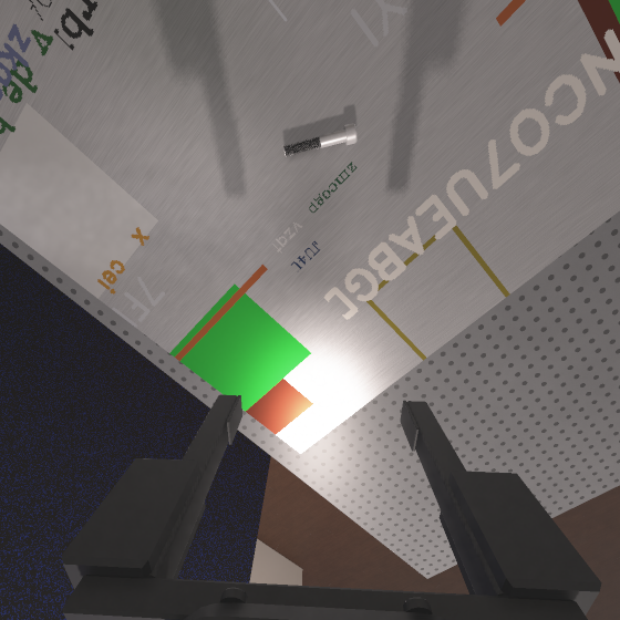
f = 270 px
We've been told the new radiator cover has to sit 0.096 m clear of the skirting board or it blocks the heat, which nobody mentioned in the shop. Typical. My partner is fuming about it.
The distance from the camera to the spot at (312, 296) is 0.18 m.
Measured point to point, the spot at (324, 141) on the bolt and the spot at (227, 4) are 0.08 m apart.
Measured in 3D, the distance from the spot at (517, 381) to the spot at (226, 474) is 0.57 m.
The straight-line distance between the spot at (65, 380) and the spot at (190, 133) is 0.51 m.
